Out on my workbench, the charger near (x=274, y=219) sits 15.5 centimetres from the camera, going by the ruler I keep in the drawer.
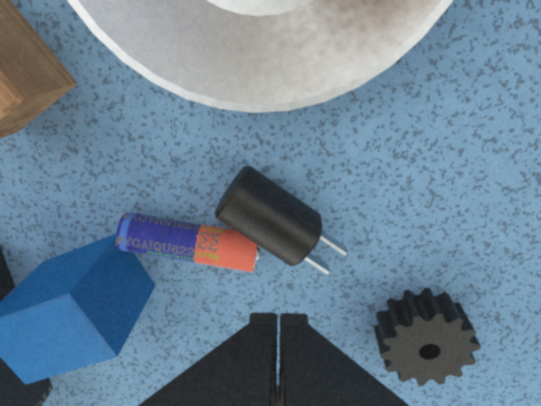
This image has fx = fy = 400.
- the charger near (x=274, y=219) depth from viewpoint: 15.5 centimetres
